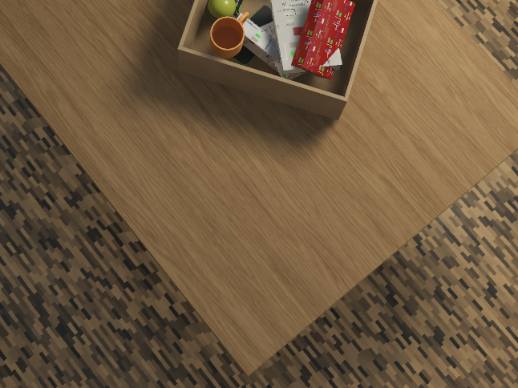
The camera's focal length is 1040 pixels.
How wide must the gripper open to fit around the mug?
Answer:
0.08 m
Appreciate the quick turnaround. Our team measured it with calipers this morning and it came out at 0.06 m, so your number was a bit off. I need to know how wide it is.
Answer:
0.06 m
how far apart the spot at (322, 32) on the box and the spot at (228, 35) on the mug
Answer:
0.17 m
